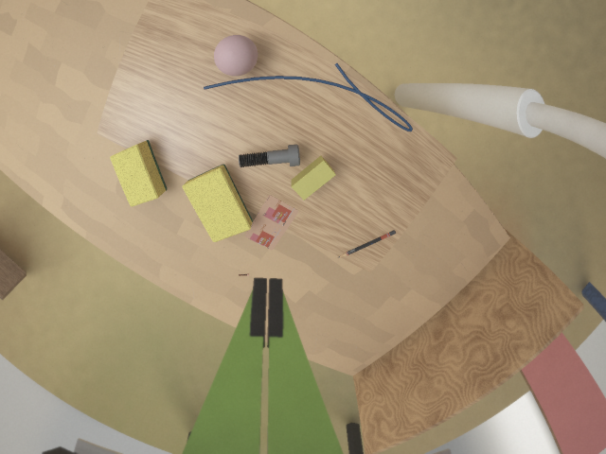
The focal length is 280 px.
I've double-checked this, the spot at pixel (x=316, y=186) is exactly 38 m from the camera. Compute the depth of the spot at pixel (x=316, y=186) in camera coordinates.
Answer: 38 m can't be right. It looks like about 38.2 centimeters.
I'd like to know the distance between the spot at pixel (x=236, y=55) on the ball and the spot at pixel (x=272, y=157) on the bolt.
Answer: 14.7 centimeters
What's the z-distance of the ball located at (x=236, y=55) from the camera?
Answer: 27.6 centimeters
